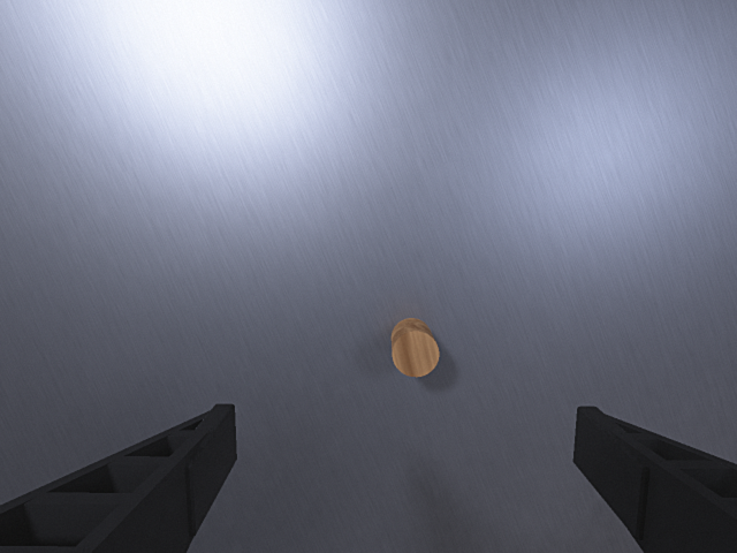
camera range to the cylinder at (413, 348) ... 22.9 centimeters.
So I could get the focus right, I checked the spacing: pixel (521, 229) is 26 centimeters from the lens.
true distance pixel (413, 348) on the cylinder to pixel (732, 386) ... 20.3 centimeters.
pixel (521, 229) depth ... 26 centimeters.
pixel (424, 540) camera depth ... 28.2 centimeters.
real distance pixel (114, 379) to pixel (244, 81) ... 20.4 centimeters.
